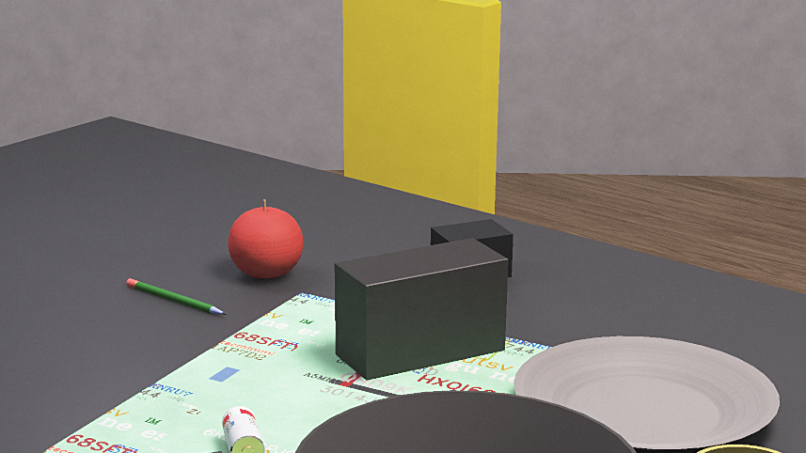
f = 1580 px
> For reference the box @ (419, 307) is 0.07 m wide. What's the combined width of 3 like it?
0.21 m.
